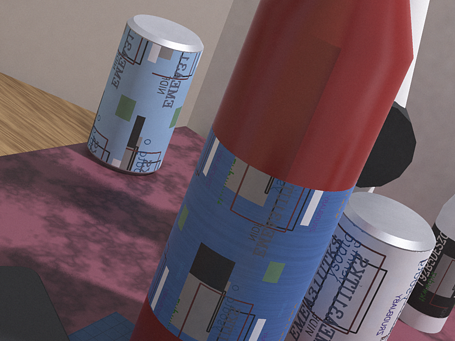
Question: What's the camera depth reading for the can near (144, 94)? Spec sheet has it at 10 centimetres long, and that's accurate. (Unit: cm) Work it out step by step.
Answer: Actual size = 10.0 cm (your figure)
Edge pixels: (119, 171), (170, 20)
Apparent size = √((170 − 119)² + (171 − 20)²) = 159 px
Focal length ≈ 950 px
Depth = focal length × actual size ÷ apparent size = 950 × 10.0 ÷ 159 = 59.7 cm
